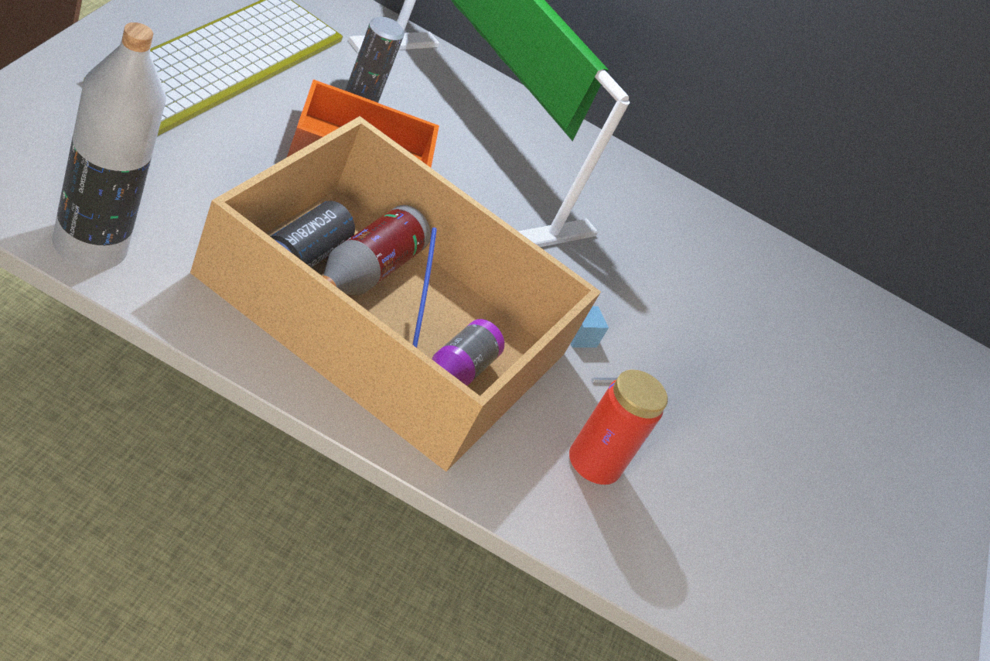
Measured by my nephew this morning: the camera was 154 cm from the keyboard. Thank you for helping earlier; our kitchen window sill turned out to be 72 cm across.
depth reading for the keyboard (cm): 154
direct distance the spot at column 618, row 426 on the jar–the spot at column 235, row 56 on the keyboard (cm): 66
